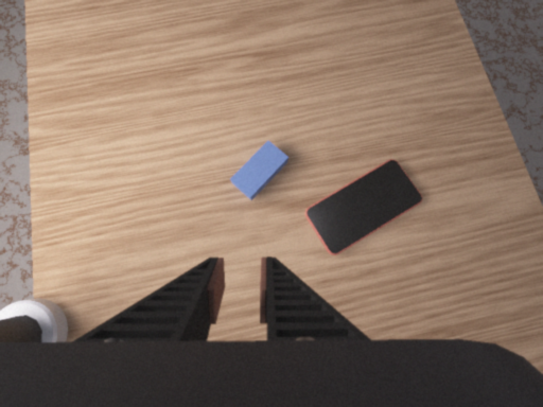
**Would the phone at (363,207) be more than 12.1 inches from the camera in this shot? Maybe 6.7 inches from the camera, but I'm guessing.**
Yes.

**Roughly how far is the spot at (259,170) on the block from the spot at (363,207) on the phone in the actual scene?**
About 6 inches.

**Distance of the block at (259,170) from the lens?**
About 14.4 inches.

